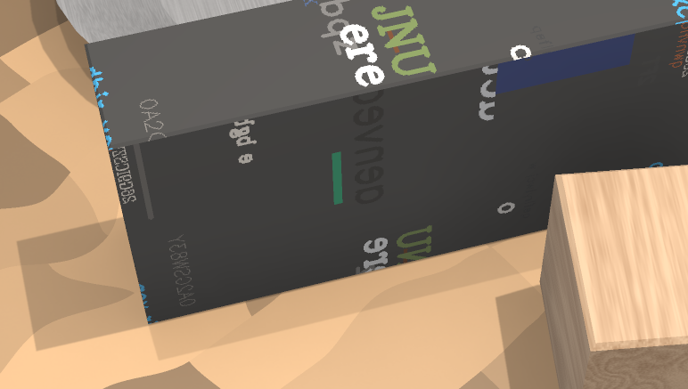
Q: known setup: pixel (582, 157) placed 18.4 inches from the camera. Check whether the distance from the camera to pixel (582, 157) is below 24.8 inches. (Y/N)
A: Y
